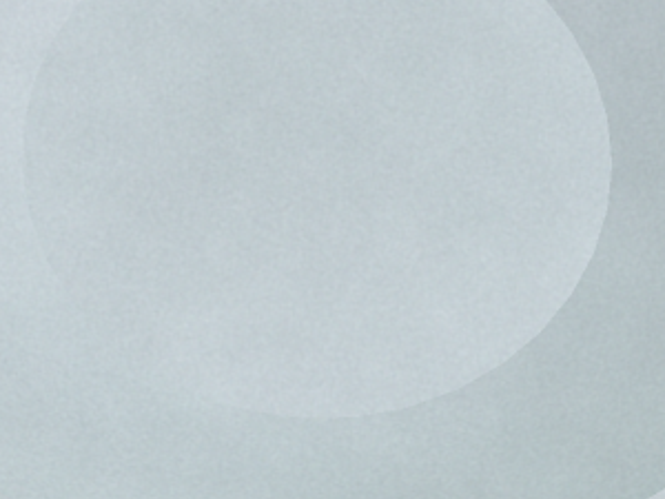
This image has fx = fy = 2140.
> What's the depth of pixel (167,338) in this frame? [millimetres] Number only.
318
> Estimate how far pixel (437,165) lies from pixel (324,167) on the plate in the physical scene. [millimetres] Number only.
18
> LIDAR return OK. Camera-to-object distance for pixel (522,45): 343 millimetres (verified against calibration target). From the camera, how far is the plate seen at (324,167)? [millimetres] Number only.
332
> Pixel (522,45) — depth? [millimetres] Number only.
343
